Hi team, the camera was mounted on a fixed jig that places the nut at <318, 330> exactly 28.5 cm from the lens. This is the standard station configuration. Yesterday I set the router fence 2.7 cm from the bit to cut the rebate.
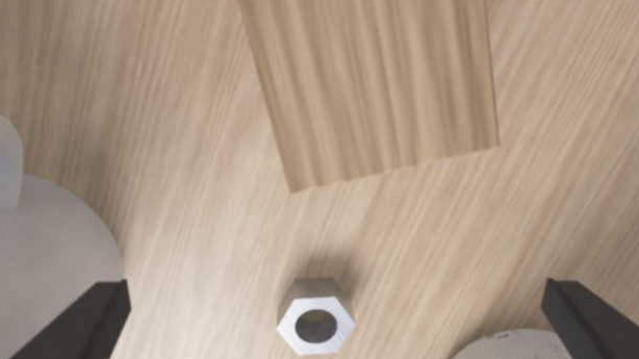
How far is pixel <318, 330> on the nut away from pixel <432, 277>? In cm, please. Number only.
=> 6.5
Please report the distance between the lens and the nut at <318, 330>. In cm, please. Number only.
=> 28.5
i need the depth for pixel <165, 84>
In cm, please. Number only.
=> 23.8
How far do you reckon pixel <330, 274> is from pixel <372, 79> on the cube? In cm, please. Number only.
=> 13.8
